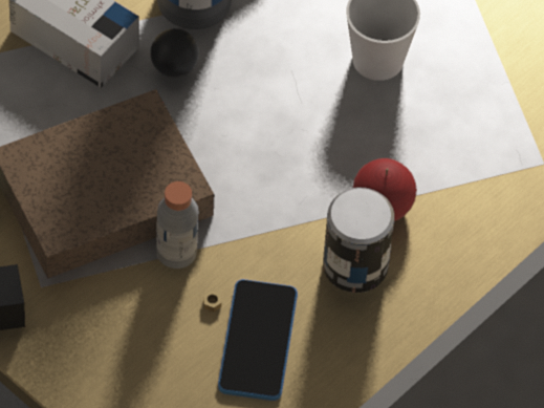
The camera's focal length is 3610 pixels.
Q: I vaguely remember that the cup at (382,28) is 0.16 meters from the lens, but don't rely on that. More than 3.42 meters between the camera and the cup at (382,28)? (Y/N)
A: Y
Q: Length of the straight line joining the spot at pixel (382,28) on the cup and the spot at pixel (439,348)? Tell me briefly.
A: Somewhere around 0.72 meters.
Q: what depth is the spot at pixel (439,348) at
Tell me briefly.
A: Approximately 3.6 meters.
